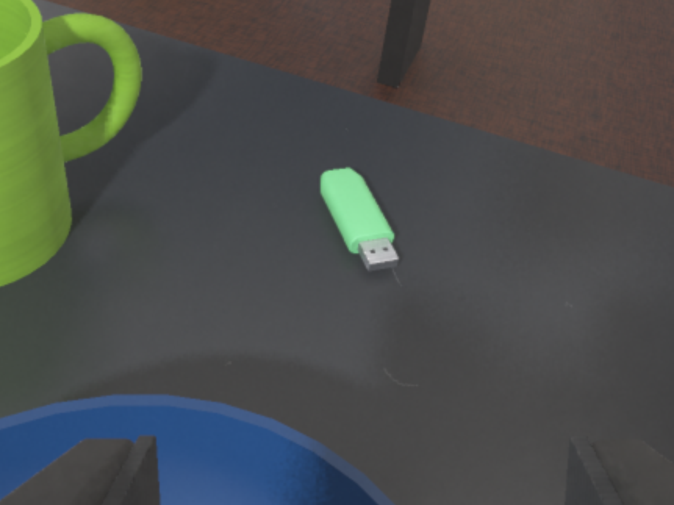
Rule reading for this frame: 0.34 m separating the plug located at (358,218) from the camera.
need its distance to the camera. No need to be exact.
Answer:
0.34 m
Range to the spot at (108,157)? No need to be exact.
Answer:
about 0.37 m
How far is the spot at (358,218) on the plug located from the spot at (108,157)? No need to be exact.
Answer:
about 0.12 m
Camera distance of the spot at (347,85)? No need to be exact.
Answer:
about 2.26 m
